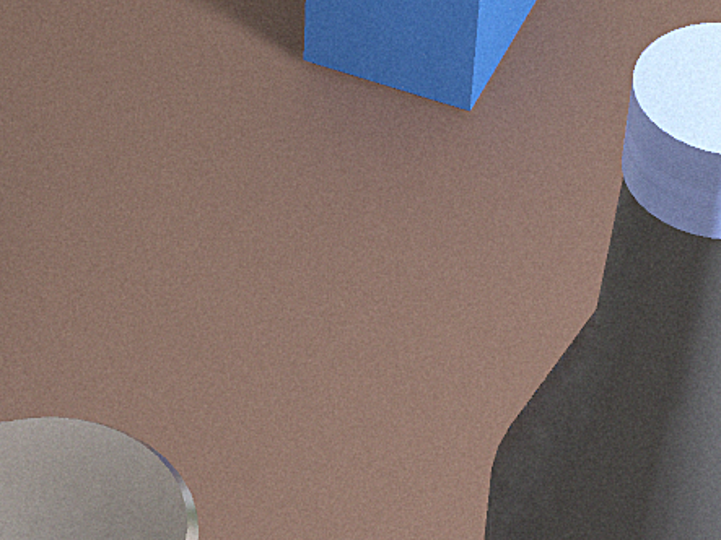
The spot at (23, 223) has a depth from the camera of 74.4 cm.
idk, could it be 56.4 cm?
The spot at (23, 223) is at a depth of 74.4 cm.
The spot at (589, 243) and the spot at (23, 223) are 14.3 cm apart.
